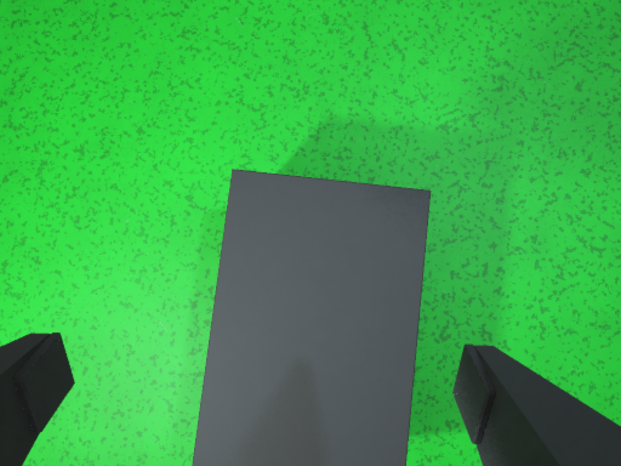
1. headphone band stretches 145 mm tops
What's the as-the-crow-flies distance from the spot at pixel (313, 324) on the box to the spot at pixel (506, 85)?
approximately 227 mm
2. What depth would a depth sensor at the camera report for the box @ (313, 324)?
approximately 211 mm
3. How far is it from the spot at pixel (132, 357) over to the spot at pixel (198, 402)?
approximately 55 mm
